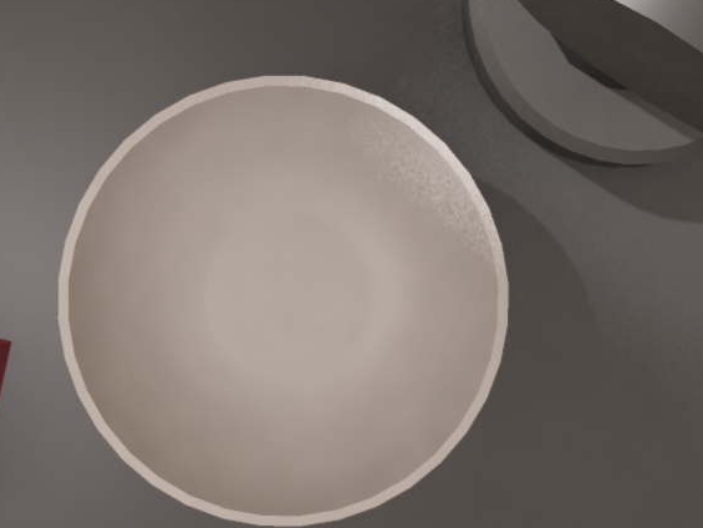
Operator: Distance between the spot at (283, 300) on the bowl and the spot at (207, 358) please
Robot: 1.2 inches
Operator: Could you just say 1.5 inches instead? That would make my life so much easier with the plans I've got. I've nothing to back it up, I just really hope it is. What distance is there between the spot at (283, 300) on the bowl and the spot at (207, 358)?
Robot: 1.2 inches
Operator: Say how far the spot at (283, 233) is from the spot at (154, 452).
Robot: 3.2 inches
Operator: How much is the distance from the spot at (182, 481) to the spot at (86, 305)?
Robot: 2.4 inches
